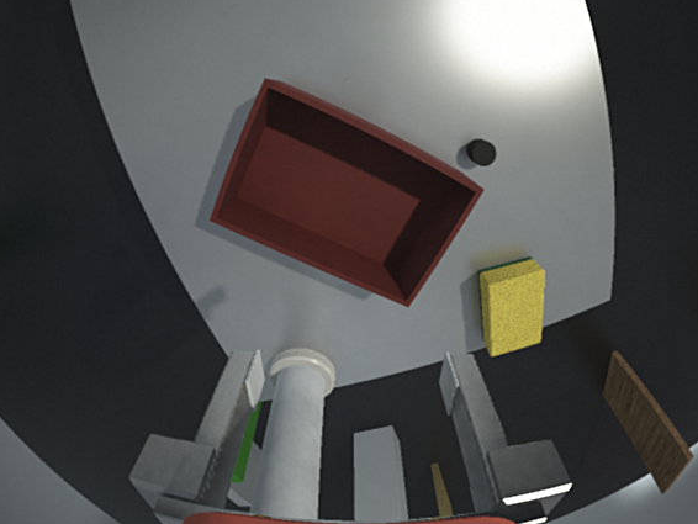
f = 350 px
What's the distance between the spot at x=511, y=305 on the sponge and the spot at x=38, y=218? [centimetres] 193.2 cm.
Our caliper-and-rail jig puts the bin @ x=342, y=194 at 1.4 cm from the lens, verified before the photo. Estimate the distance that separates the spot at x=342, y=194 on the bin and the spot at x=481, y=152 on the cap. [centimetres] 14.9 cm.
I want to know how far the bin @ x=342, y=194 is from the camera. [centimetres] 1.4 cm can't be right. It looks like about 36.1 cm.
